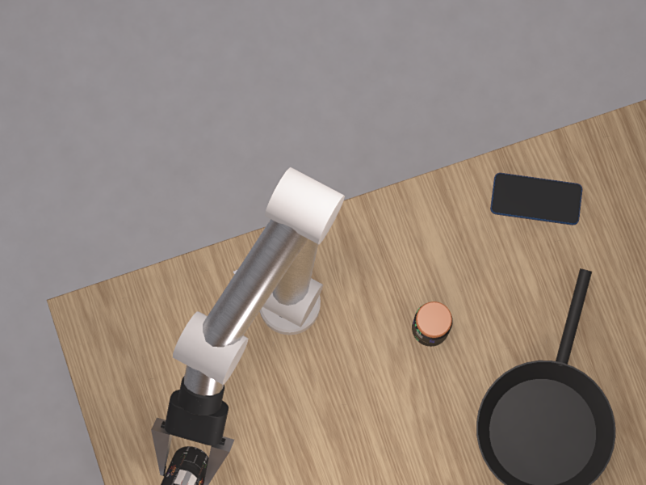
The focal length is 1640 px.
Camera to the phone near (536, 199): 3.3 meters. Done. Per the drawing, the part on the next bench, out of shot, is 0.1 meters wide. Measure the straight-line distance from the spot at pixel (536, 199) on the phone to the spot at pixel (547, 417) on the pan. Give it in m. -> 0.4 meters.
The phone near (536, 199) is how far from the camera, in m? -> 3.3 meters.
